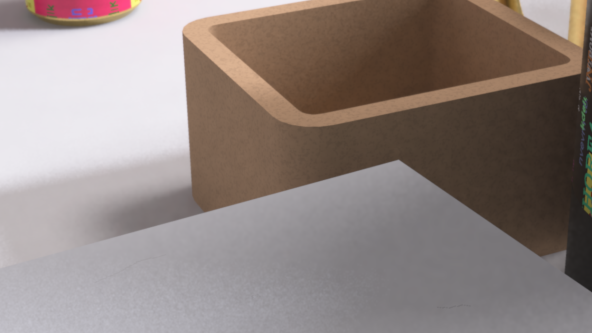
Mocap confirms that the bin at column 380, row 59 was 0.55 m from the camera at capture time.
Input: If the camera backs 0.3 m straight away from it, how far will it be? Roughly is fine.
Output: 0.85 m
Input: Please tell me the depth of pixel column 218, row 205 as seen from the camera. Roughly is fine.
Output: ~0.51 m
